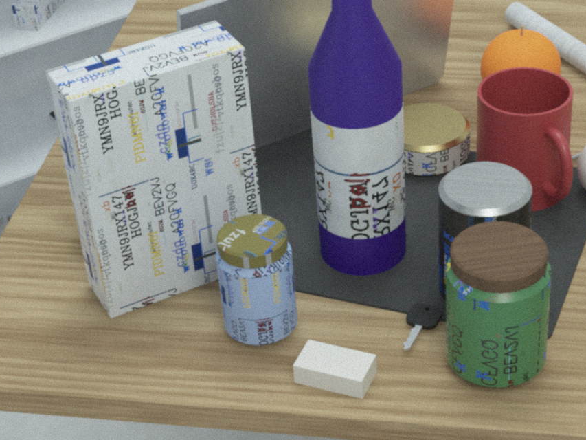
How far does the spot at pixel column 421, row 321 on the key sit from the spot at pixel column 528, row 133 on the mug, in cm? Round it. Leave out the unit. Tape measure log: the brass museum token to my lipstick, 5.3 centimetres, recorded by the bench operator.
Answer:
20
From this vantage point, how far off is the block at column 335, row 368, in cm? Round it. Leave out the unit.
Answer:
104
